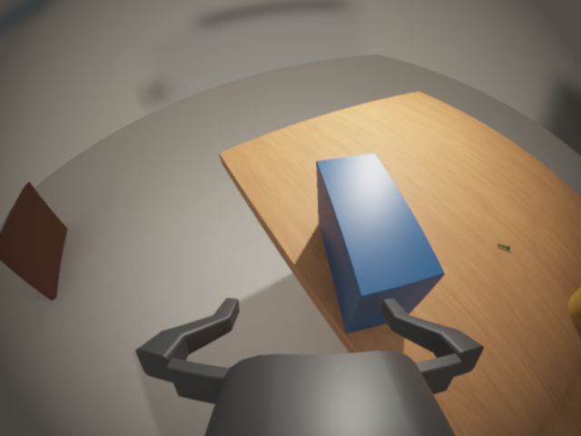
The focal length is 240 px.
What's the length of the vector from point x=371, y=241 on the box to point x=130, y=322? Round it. 139 centimeters.
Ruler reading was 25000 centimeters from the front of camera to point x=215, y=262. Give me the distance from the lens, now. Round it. It looks closer to 125 centimeters, so I'd double-check that 25000 centimeters.
